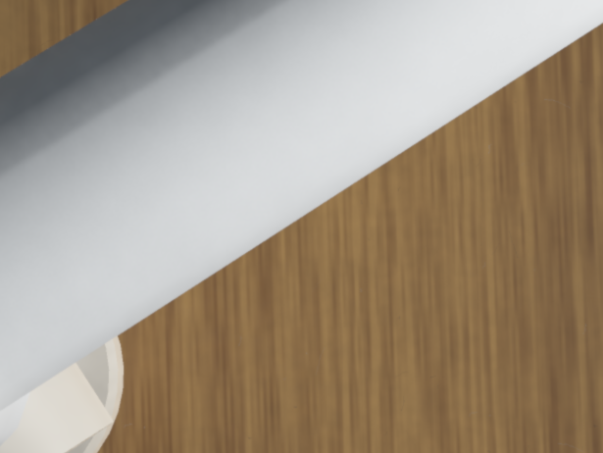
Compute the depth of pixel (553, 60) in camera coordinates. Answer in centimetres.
About 97.1 cm.
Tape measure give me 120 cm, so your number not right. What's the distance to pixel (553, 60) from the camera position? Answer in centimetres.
120 cm.
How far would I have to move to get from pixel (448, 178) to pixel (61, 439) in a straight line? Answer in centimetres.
About 32.6 cm.
